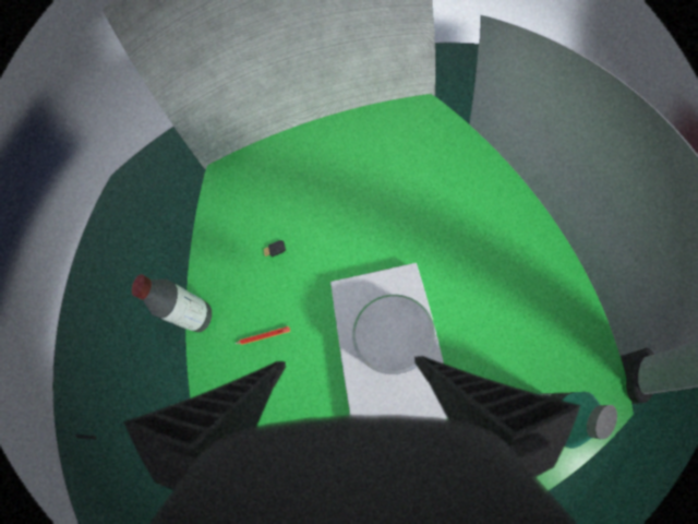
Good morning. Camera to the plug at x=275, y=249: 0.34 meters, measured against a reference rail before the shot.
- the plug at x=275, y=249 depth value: 0.34 meters
